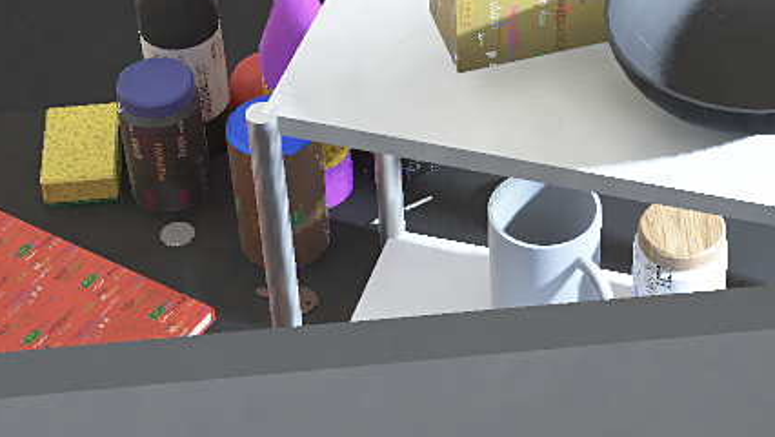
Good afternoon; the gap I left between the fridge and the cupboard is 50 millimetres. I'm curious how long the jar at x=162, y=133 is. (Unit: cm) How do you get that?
Depth ≈ 146.5 cm
Edges: (151, 59), (176, 210)
Span in pixels = √((176 - 151)² + (210 - 59)²) = 153 px
Focal length ≈ 1970 px
Physical span = depth × span in pixels / focal length = 146.5 × 153 / 1970 = 11.4 cm
